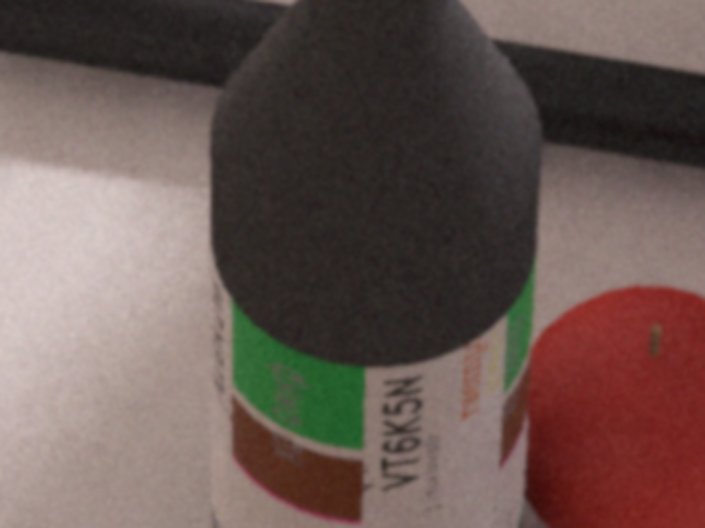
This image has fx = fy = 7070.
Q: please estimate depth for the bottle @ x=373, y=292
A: About 1.6 m.
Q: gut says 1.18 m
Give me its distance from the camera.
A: 1.6 m from the camera.
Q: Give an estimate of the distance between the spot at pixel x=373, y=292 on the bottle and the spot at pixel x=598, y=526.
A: It's about 0.16 m.
